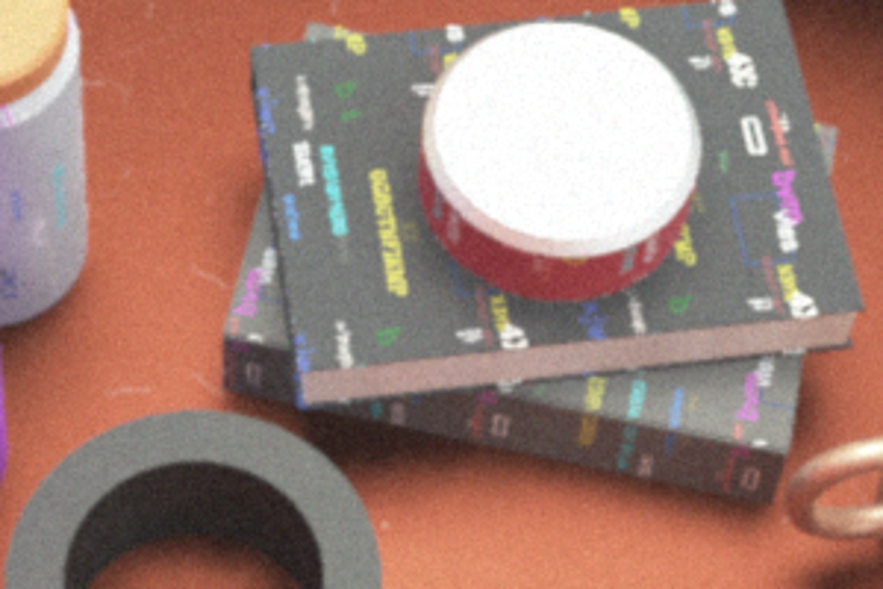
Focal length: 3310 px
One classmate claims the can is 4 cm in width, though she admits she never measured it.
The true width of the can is 8 cm.
